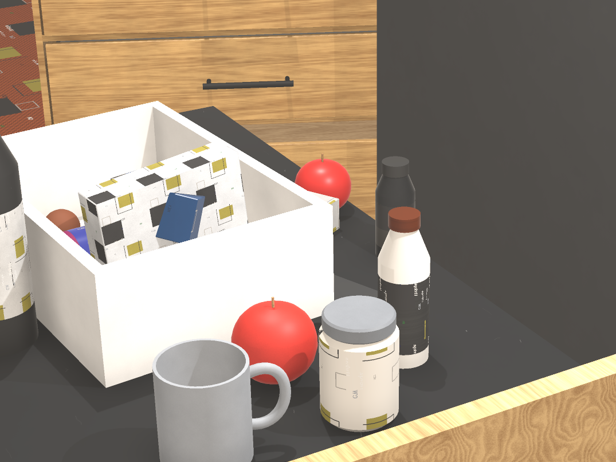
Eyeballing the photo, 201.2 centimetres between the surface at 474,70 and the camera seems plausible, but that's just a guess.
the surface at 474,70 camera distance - 187.3 centimetres
